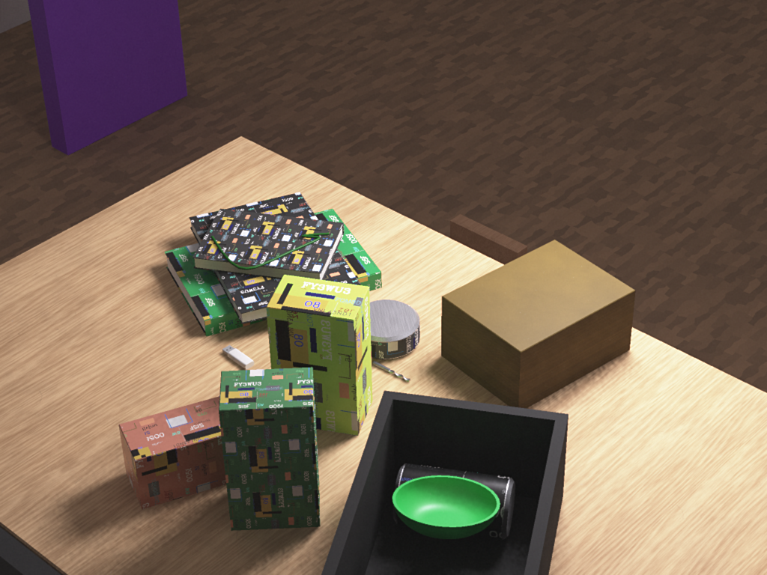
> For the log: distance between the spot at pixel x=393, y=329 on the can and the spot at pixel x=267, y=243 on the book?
22 centimetres
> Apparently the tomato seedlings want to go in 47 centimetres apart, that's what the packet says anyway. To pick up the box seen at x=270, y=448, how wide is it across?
10 centimetres
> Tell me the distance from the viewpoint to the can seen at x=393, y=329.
194 centimetres
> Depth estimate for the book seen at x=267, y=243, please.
205 centimetres
